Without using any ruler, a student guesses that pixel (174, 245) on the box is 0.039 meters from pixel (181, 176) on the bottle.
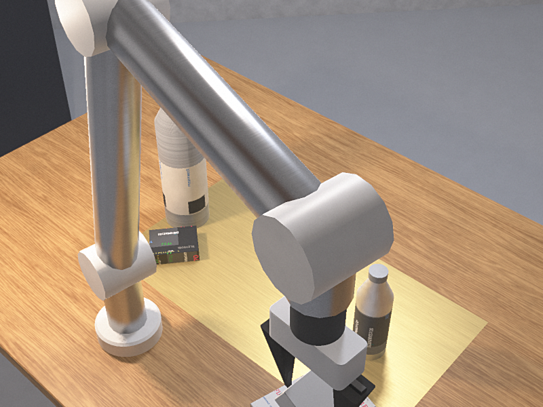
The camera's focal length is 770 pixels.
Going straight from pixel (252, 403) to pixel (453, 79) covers 2.494 meters.
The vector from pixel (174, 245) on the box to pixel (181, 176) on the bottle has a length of 0.131 meters.
